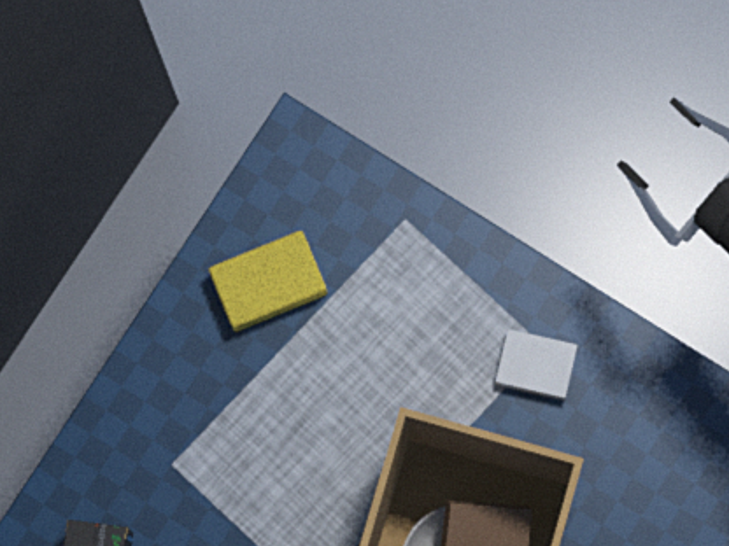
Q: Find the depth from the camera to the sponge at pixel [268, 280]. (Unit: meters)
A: 3.88 meters
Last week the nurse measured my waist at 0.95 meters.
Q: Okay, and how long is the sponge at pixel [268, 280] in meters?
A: 0.11 meters
